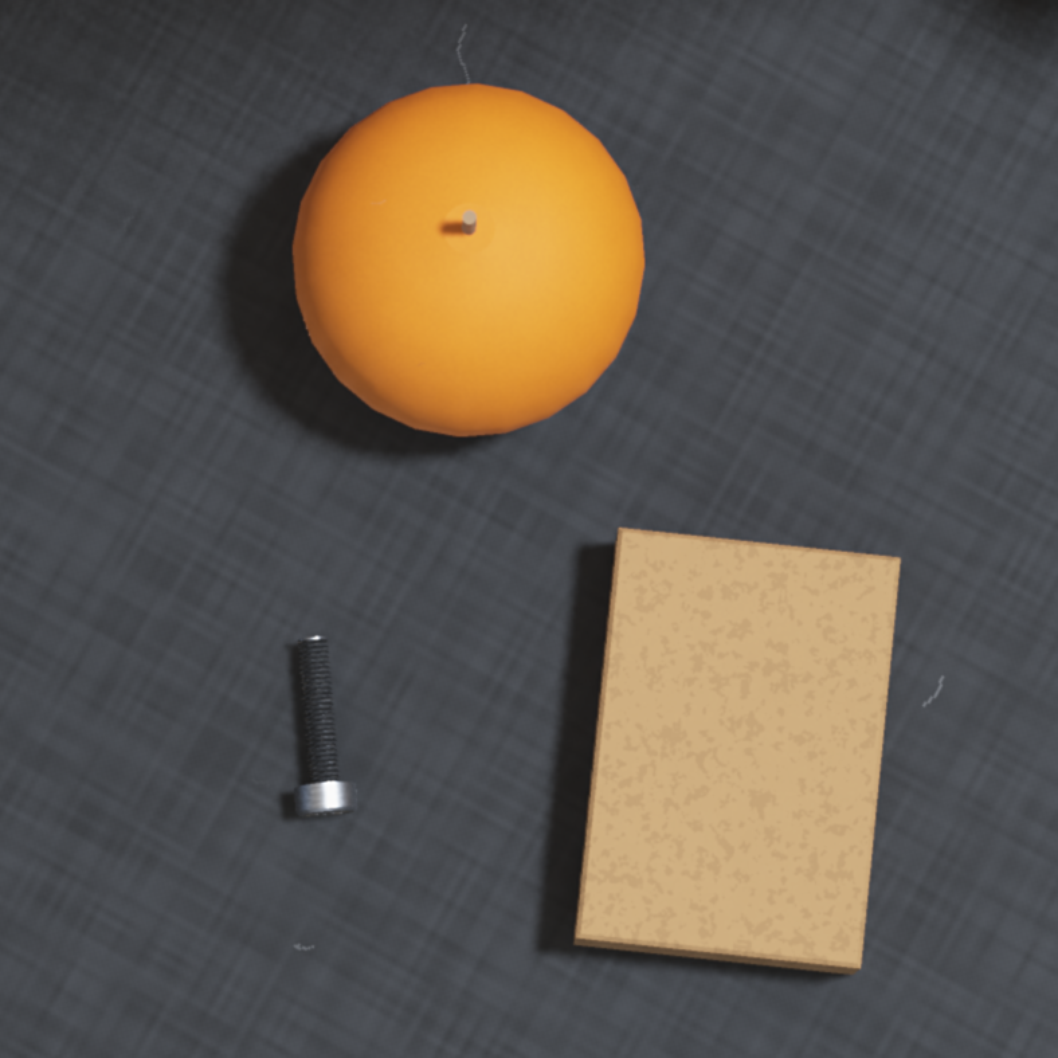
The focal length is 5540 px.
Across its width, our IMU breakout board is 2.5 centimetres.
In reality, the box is 5.2 centimetres wide.
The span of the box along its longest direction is 7.6 centimetres.
